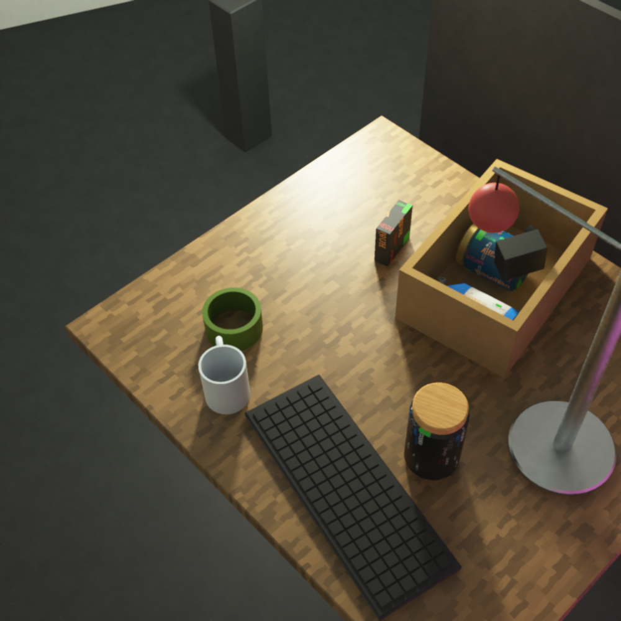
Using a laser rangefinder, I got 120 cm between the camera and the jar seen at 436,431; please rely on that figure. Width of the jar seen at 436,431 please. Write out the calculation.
Distance from the camera: about 120.0 cm, as given
Endpoints: (407, 425), (464, 437)
Apparent span = sqrt((464 - 407)^2 + (437 - 425)^2) = 58 px
Focal length: about 880 px
True span = distance from the camera * apparent span / focal length = 120.0 * 58 / 880 = 7.9 cm
